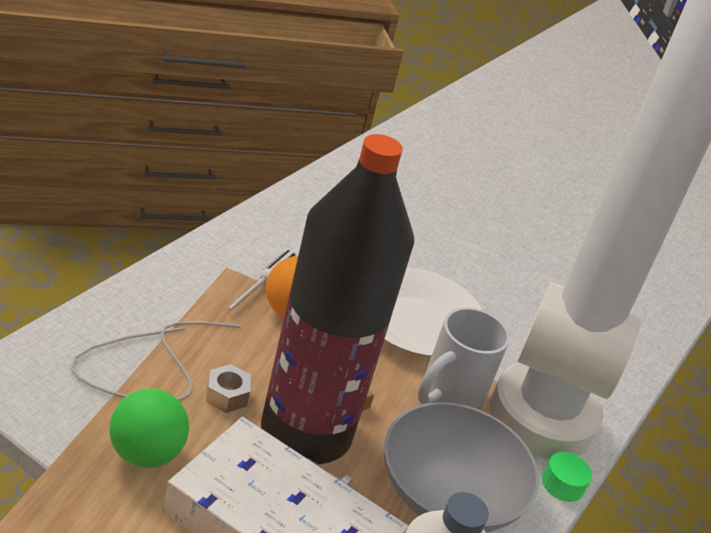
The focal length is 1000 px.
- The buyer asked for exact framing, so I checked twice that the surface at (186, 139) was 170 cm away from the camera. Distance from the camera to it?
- 170 cm.
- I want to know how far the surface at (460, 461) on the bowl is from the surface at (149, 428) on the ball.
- 21.7 cm.
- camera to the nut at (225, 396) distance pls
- 67.2 cm.
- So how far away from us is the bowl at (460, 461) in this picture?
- 68.8 cm.
